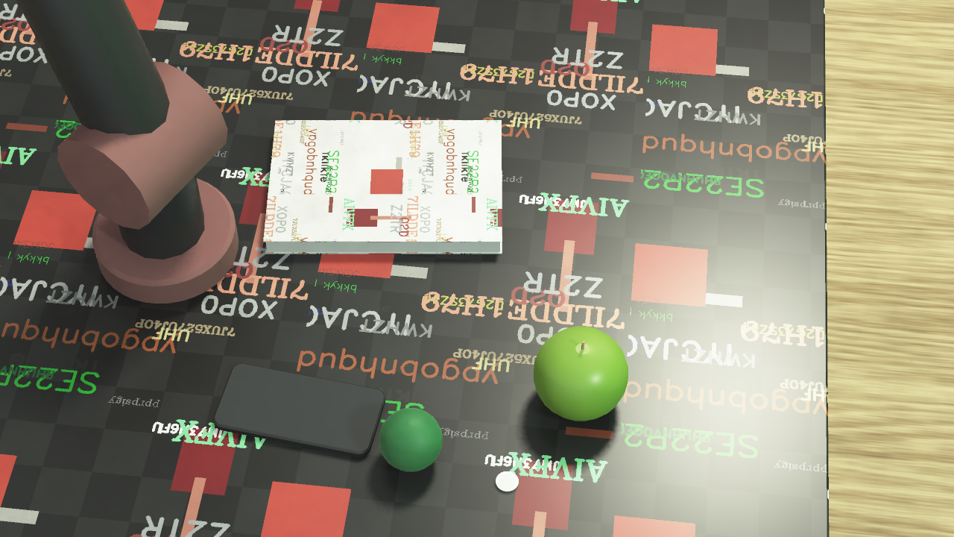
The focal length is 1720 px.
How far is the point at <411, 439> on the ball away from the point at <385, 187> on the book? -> Just about 0.3 meters.
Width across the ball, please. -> Probably around 0.05 meters.
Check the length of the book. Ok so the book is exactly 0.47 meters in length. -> The answer is 0.47 meters.
